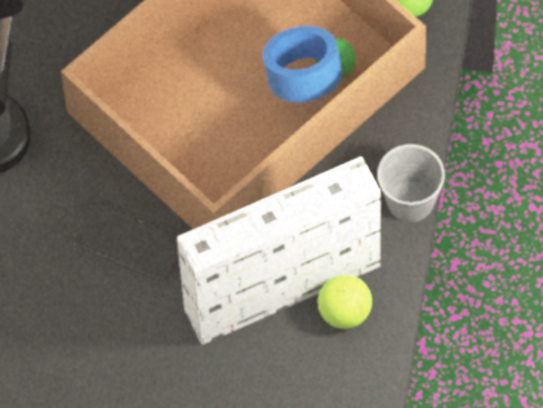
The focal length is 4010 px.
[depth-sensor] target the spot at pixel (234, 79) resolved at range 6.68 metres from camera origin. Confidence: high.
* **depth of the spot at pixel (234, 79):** 6.68 metres.
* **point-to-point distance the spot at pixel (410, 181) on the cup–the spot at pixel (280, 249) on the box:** 0.38 metres.
